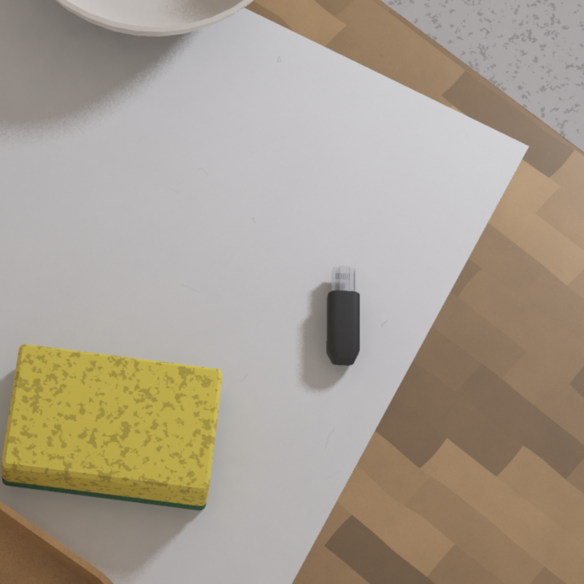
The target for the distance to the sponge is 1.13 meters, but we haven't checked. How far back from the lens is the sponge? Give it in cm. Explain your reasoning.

Actual span ~ 7.2 cm
Edges: (102, 497), (120, 356)
Apparent span = sqrt((120 - 102)**2 + (497 - 356)**2) = 142 px
Focal length ~ 2730 px
Depth = focal length * actual span / apparent span = 2730 * 7.2 / 142 = 138.4 cm
